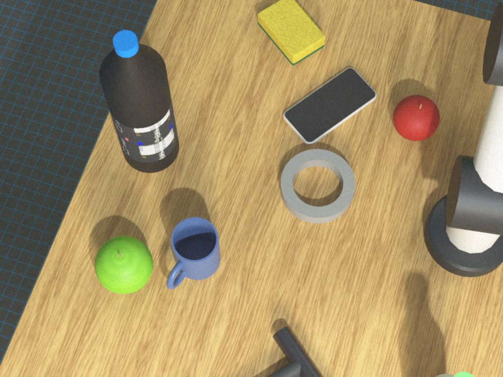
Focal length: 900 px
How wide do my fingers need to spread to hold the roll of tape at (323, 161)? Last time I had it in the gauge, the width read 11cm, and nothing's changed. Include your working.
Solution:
True size ≈ 11.0 cm (given)
There's nothing to calculate: the width is 11.0 cm.
